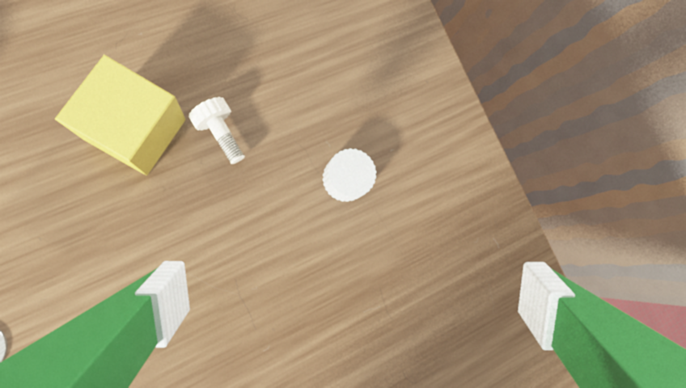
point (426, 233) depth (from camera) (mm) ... 247
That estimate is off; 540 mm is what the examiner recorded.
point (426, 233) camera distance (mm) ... 540
